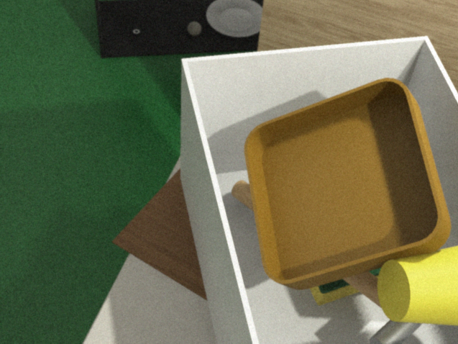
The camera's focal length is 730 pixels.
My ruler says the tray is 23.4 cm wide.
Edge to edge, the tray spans 23.4 cm.
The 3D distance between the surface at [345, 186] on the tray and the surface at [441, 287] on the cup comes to 18.5 cm.
